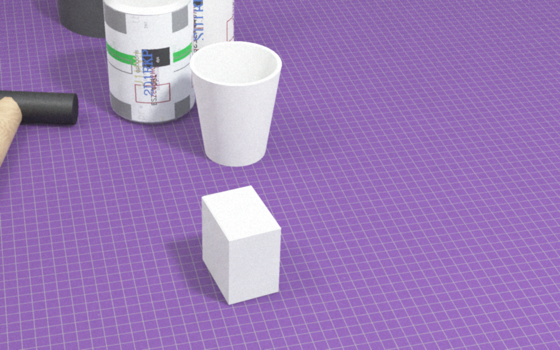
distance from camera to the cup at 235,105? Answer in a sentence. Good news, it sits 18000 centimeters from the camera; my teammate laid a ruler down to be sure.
That 18000 centimeters doesn't fit this picture. I'd estimate 78.4 centimeters.

